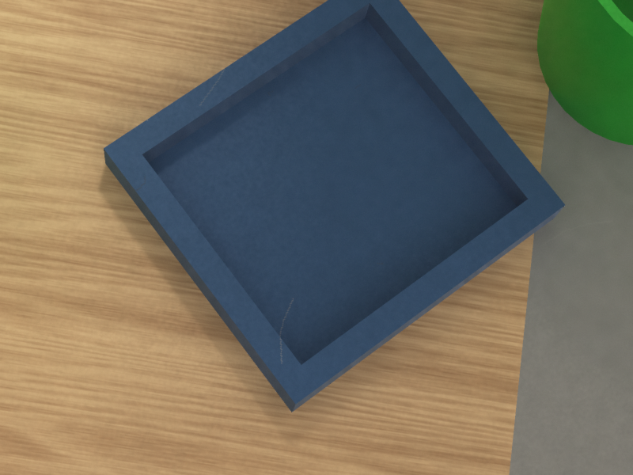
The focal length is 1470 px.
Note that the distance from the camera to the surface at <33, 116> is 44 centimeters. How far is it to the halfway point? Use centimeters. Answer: 22 cm
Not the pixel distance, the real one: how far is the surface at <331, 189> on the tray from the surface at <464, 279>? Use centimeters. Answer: 4.9 cm
